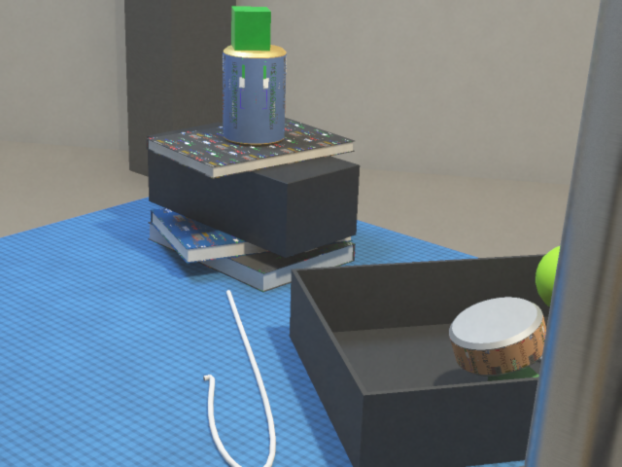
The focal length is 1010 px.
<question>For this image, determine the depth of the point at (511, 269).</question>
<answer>107 centimetres</answer>
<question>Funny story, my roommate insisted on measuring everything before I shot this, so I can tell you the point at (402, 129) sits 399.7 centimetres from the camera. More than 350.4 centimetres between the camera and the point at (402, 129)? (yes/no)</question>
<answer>yes</answer>
